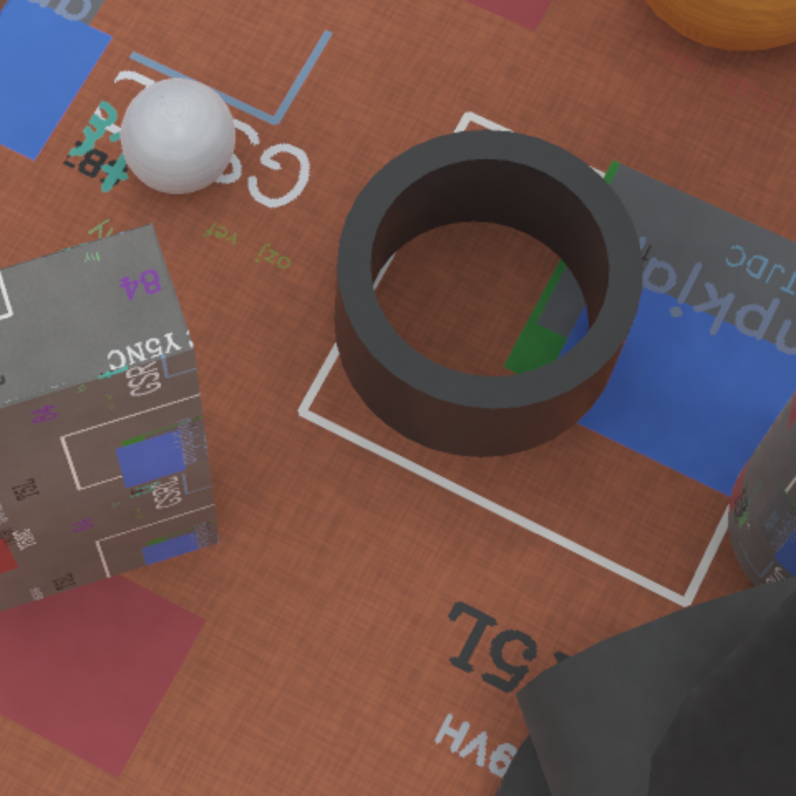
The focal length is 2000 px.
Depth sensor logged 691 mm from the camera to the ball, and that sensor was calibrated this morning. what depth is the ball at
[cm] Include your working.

Depth ≈ 69.1 cm (from the question)
No estimate is needed, so the answer is 69.1 cm.
